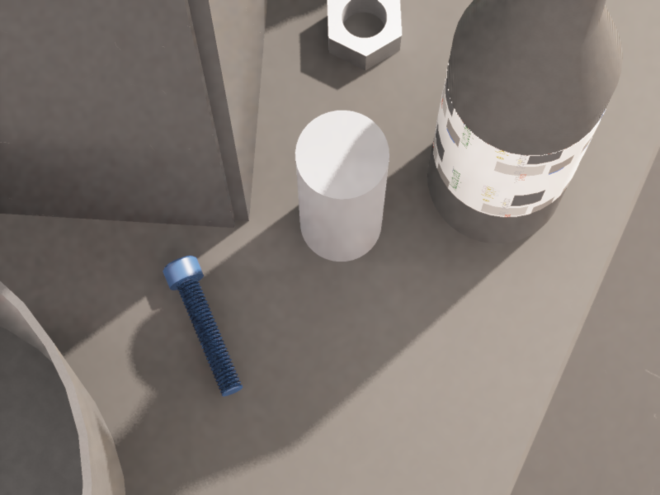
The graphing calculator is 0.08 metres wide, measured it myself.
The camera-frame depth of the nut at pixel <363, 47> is 0.65 metres.
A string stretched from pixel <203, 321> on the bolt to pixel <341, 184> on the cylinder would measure 0.1 metres.
